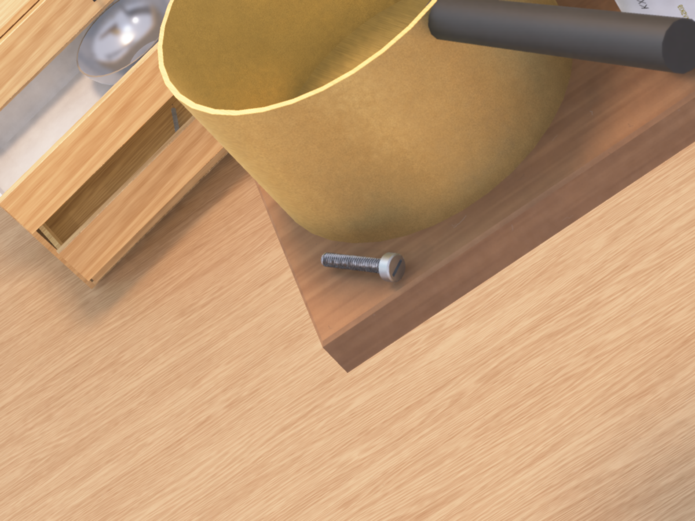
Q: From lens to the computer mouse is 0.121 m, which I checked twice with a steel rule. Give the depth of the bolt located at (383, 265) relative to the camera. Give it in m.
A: Maybe 0.796 m.
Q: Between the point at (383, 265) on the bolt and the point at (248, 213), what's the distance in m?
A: Estimated: 1.696 m.
